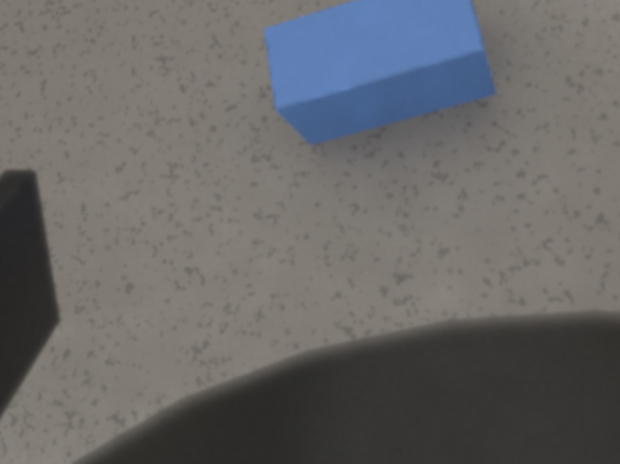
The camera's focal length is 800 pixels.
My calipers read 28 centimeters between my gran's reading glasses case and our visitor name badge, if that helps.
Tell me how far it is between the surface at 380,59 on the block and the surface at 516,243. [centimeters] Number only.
6.4
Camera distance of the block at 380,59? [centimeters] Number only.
21.7
